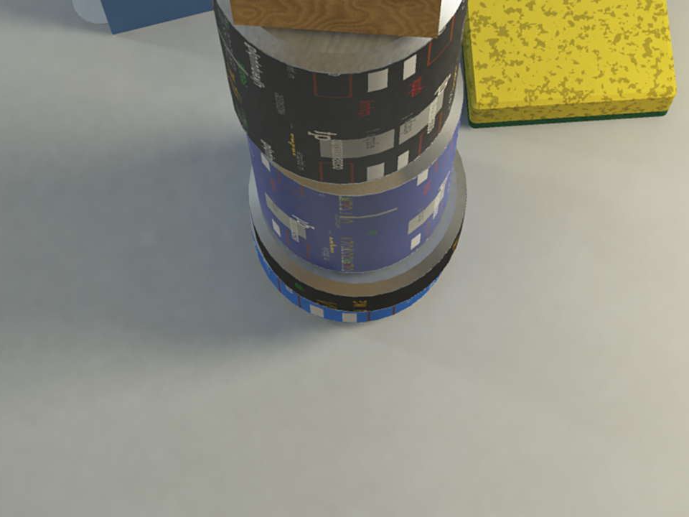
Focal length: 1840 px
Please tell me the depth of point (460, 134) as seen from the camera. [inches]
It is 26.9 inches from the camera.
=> 26.9 inches
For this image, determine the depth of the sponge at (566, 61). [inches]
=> 26.2 inches
